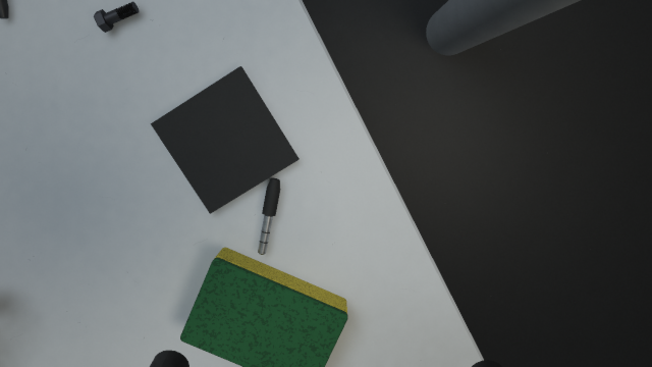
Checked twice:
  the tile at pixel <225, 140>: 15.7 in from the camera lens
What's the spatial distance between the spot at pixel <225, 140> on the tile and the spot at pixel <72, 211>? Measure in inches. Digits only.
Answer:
6.1
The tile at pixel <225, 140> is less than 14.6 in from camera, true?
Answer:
no
